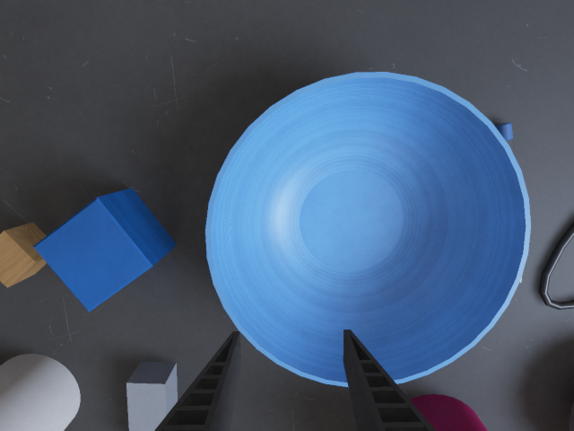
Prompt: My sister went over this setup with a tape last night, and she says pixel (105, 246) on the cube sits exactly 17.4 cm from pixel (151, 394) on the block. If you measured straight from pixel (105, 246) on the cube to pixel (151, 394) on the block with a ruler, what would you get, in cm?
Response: 17.4 cm

